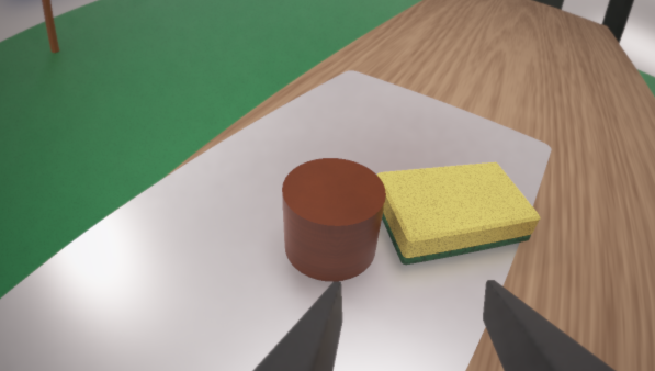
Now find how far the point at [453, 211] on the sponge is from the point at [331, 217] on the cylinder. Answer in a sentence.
In the real scene, the point at [331, 217] on the cylinder and the point at [453, 211] on the sponge are separated by 92 millimetres, point to point.
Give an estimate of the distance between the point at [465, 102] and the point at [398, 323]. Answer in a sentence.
The direct distance between the point at [465, 102] and the point at [398, 323] works out to 308 millimetres.
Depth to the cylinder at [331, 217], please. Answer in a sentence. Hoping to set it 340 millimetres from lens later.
In camera coordinates, the cylinder at [331, 217] has a depth of 215 millimetres.
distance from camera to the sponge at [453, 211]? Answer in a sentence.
In camera coordinates, the sponge at [453, 211] has a depth of 258 millimetres.
